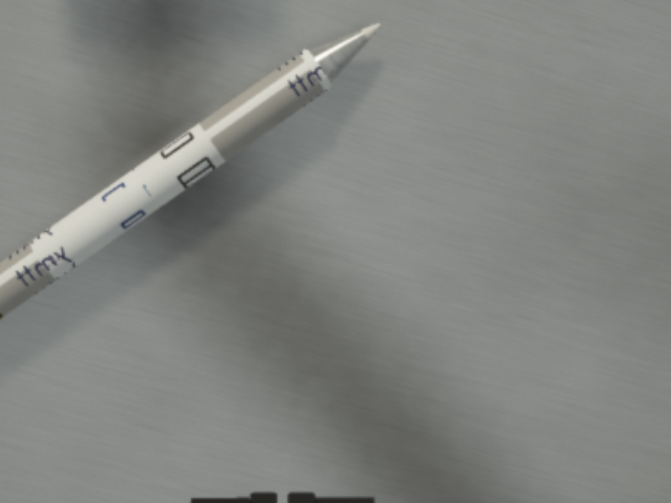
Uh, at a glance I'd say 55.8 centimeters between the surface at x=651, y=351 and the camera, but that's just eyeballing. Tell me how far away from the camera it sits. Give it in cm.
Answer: About 37.5 centimeters
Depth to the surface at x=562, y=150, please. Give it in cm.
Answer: About 36 centimeters
